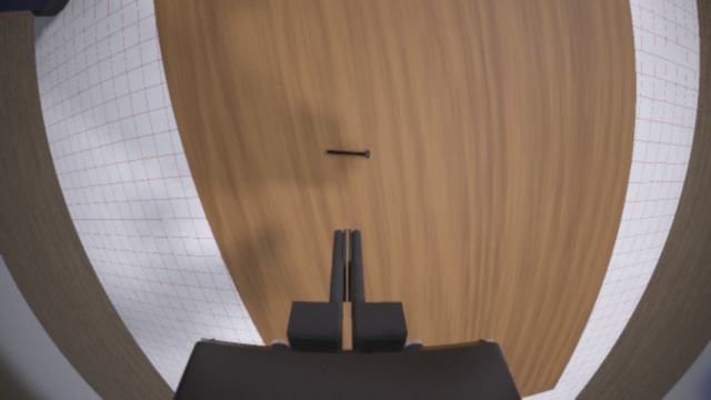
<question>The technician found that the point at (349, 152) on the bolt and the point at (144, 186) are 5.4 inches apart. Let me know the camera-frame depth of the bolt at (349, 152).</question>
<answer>That's 5.7 inches.</answer>
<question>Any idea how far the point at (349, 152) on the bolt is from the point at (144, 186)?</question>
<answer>No need to estimate: it's 5.4 inches.</answer>
